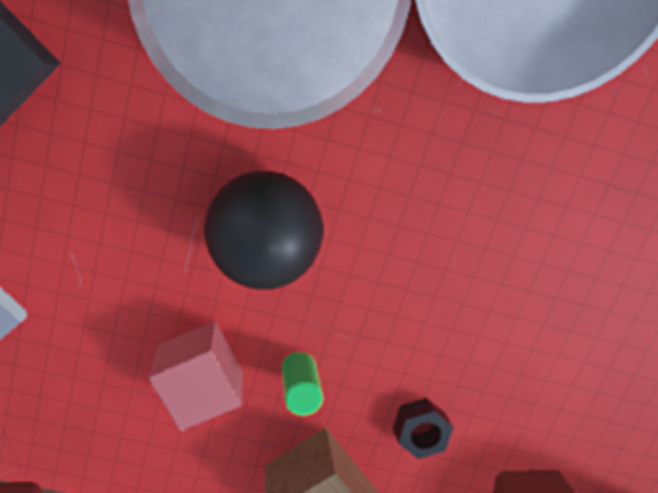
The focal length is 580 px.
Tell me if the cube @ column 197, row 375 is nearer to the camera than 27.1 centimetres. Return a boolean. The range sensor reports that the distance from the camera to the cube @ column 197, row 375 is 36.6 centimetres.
false
